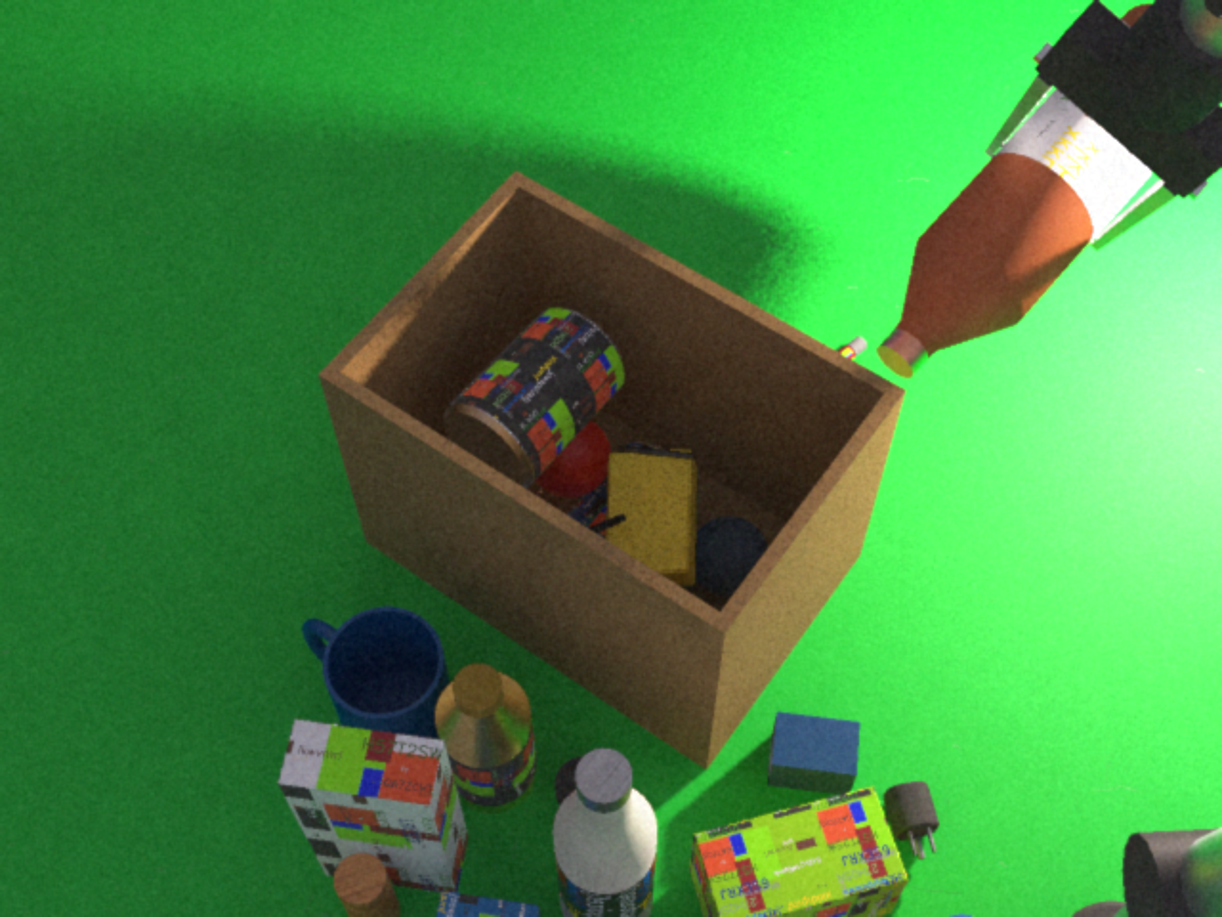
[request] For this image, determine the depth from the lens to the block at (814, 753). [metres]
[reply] 1.063 metres
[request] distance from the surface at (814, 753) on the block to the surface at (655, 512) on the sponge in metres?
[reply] 0.189 metres
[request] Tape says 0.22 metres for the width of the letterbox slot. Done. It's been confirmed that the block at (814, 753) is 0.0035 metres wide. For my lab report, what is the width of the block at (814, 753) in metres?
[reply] I think there's been a mix-up: it looks like 0.055 metres, not 0.0035 metres.
